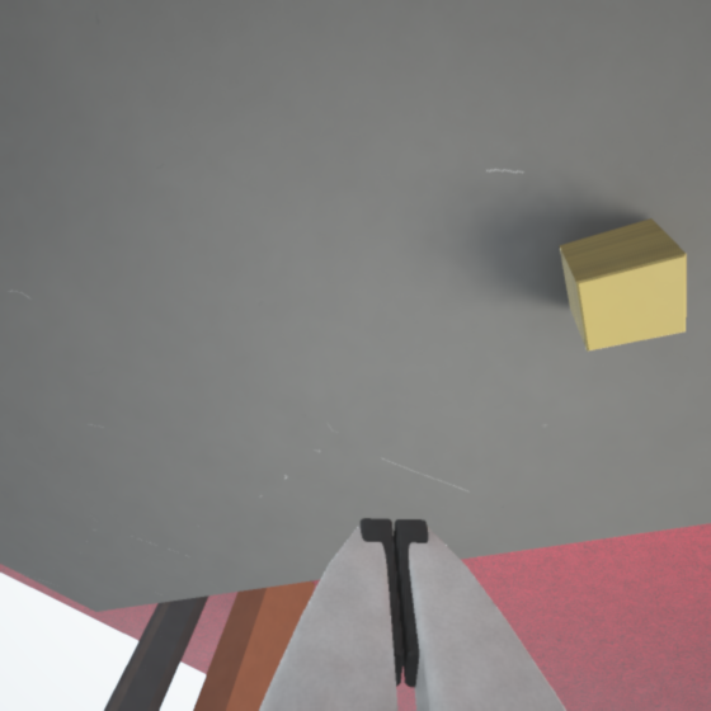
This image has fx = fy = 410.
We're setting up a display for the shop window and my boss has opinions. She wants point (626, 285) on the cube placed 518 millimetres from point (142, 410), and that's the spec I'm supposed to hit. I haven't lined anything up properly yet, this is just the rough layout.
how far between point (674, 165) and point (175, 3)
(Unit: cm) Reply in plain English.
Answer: approx 19.2cm
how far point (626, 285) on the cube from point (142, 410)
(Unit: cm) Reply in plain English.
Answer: Estimated: 31.2cm.
